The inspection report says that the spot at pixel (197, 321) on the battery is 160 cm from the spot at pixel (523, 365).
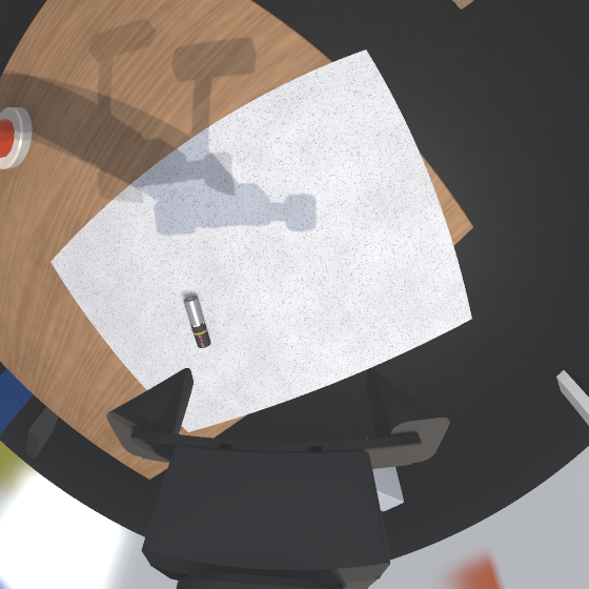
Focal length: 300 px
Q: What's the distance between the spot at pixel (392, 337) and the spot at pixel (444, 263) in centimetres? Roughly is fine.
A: It comes to 9 cm.
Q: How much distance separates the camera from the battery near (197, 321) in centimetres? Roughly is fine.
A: The depth is 27 cm.
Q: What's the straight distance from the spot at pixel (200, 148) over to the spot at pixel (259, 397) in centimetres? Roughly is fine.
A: I get 26 cm.
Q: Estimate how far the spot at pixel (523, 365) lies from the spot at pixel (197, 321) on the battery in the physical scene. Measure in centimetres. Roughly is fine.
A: From what you told me, 160 cm.
